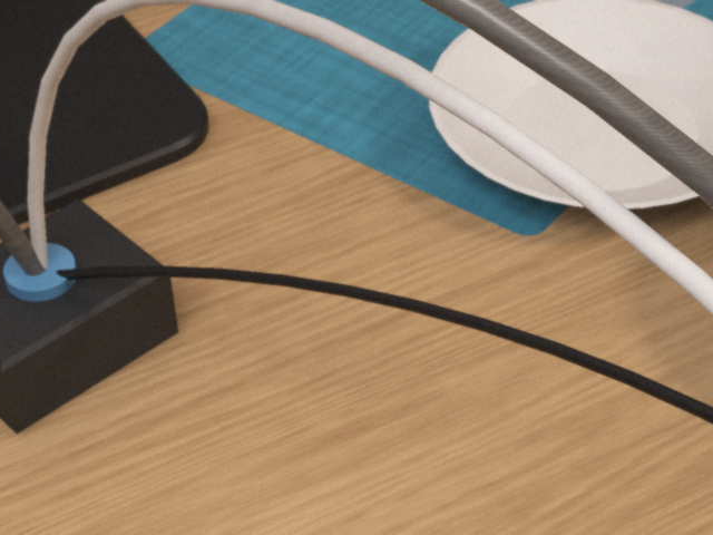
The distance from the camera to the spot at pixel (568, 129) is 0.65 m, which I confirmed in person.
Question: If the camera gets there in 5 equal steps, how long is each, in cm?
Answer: 13cm

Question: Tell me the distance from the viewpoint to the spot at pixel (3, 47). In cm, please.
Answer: approximately 69.1cm

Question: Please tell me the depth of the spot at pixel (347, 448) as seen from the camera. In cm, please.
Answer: approximately 54.3cm

